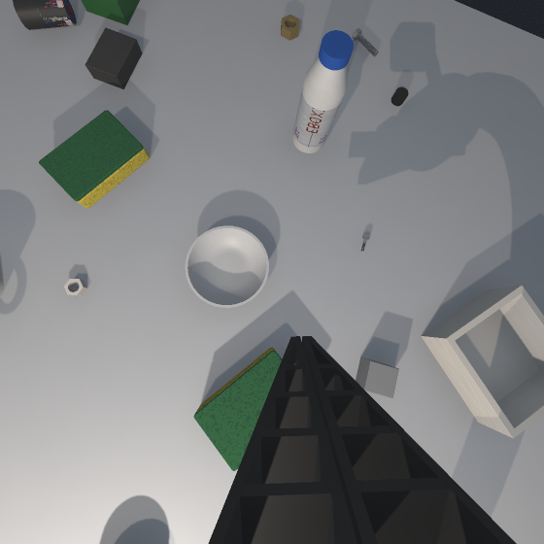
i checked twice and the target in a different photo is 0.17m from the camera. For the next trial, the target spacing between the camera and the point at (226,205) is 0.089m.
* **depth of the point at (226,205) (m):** 0.396
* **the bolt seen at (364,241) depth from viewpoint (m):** 0.393
